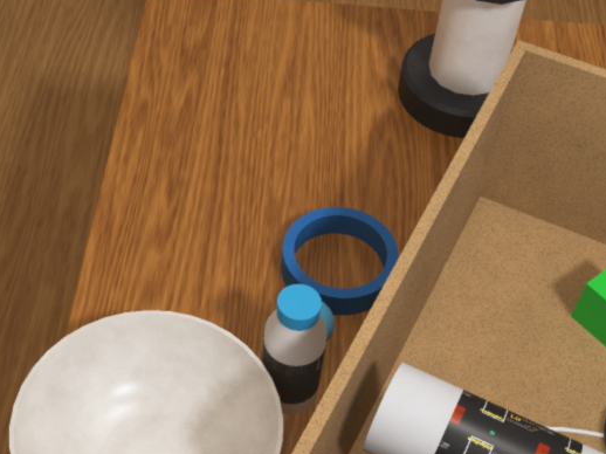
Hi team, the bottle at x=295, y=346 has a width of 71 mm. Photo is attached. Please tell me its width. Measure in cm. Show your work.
Physical size ≈ 7.1 cm (your figure)
No estimate is needed, so the answer is 7.1 cm.
